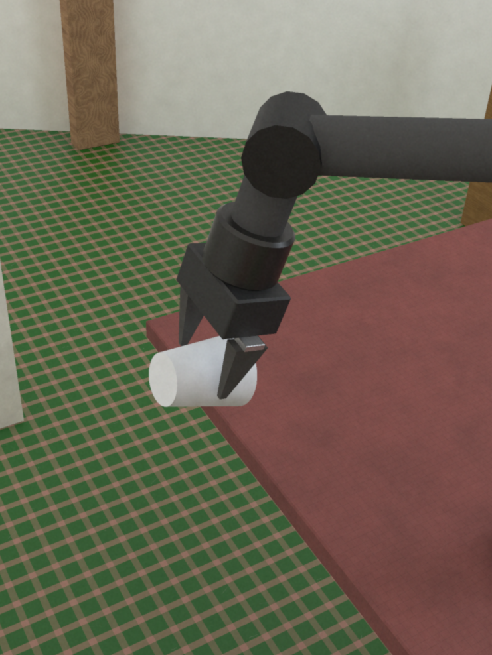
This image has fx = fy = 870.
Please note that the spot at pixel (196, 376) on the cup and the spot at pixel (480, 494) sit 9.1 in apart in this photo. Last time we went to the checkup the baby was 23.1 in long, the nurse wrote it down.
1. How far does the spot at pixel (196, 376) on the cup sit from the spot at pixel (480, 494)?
9.1 in
